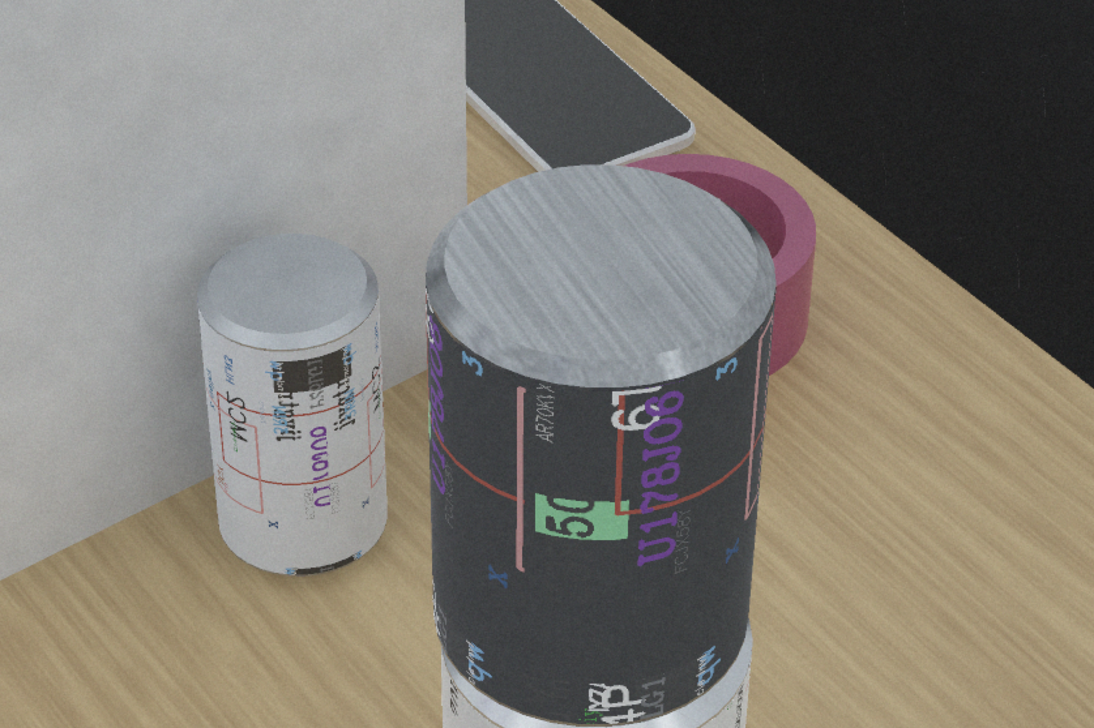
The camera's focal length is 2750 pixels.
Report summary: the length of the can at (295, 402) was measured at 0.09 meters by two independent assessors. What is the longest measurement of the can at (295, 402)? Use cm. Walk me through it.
Physical size ≈ 9.0 cm (your figure)
No estimate is needed, so the answer is 9.0 cm.
